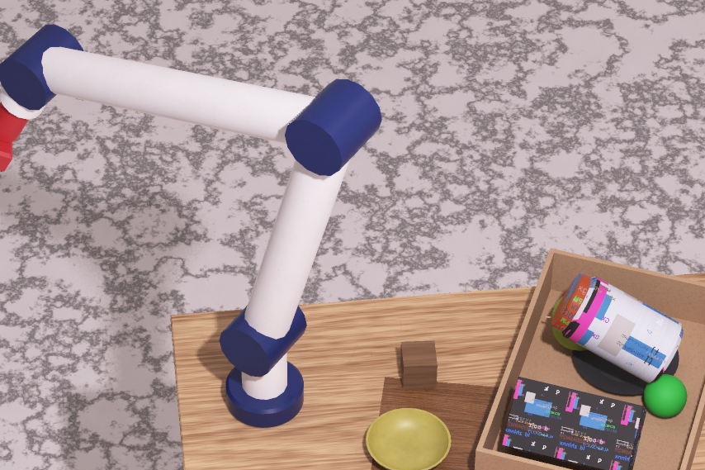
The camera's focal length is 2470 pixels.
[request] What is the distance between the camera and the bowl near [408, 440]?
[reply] approx. 323cm
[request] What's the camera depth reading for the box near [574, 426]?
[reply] approx. 315cm
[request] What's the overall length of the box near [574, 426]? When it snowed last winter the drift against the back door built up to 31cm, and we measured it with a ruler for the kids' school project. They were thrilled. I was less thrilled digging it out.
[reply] approx. 17cm
